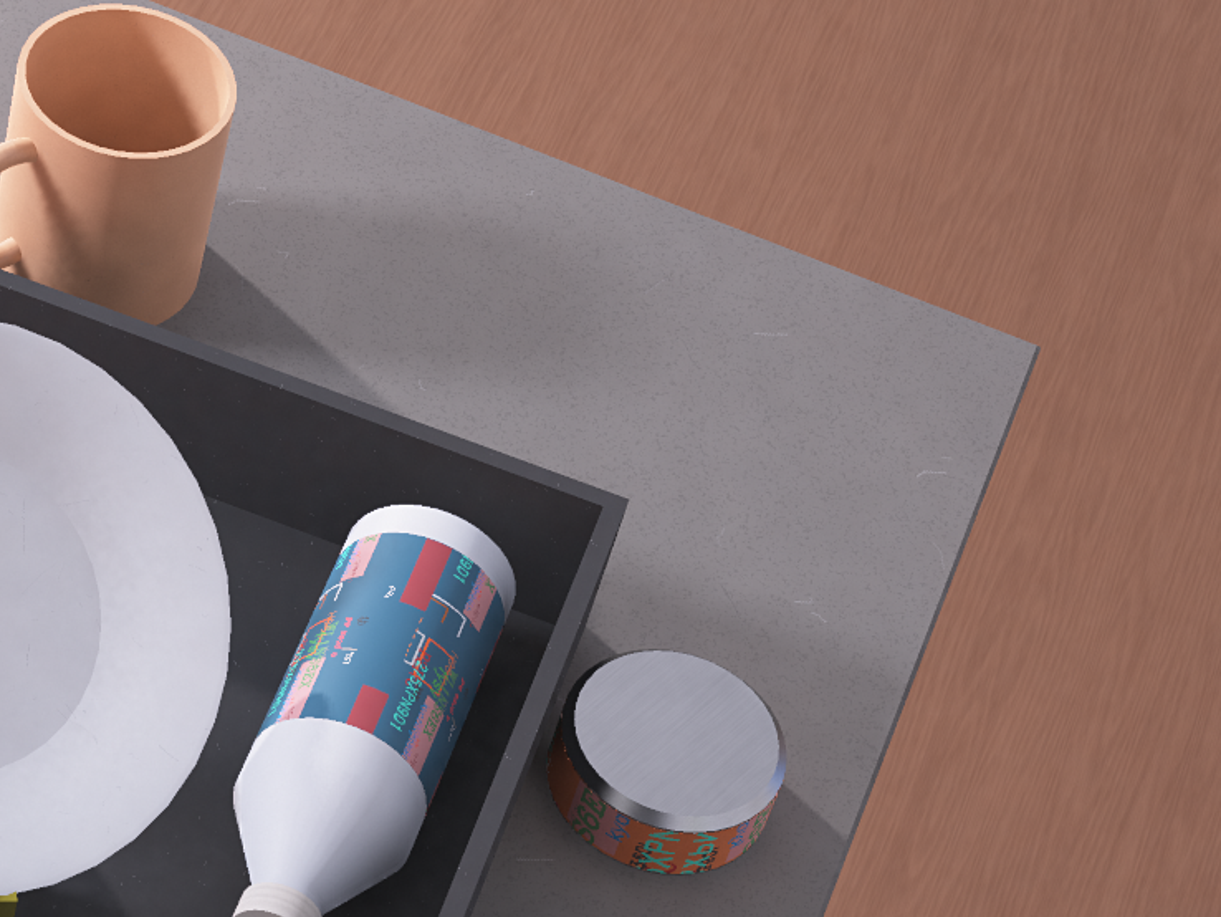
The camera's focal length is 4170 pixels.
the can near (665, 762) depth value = 1.53 m
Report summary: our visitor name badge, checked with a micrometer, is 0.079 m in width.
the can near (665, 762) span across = 0.08 m
